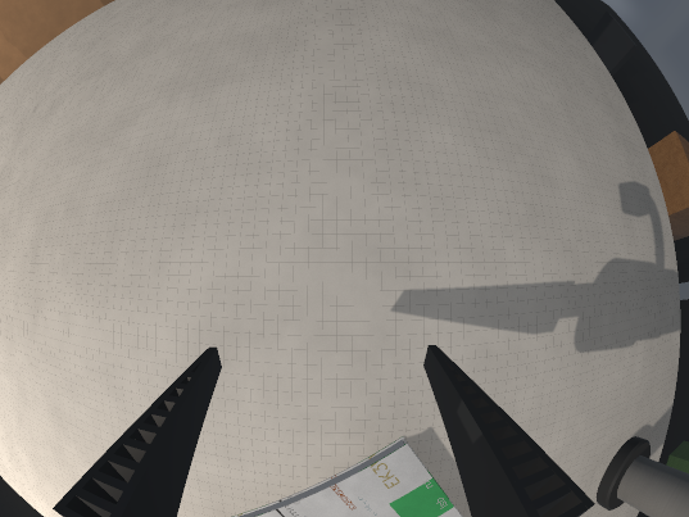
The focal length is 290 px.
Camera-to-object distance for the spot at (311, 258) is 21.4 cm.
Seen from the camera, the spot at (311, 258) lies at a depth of 21.4 cm.
